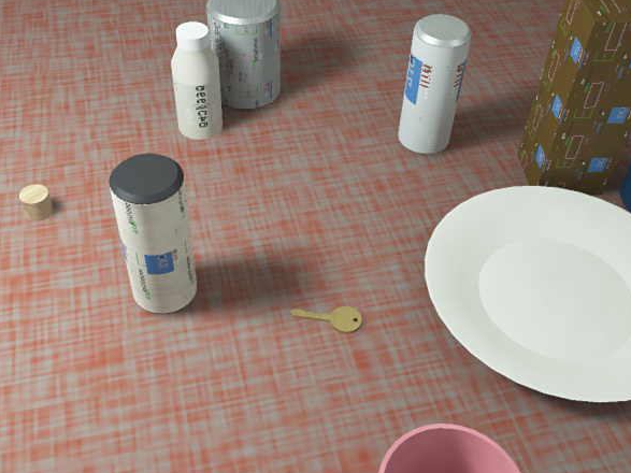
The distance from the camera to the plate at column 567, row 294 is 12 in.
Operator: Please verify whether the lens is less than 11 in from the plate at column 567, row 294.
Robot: no
